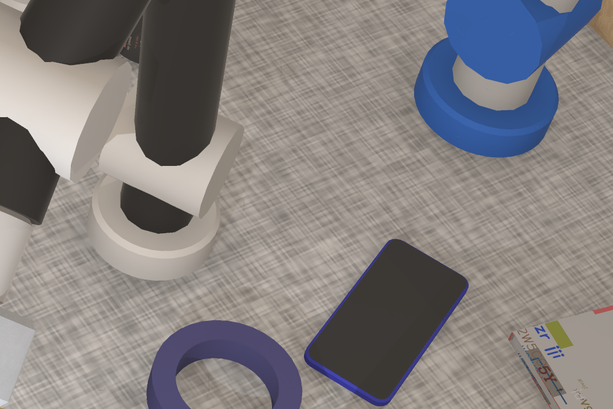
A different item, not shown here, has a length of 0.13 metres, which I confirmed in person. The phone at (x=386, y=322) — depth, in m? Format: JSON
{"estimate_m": 1.5}
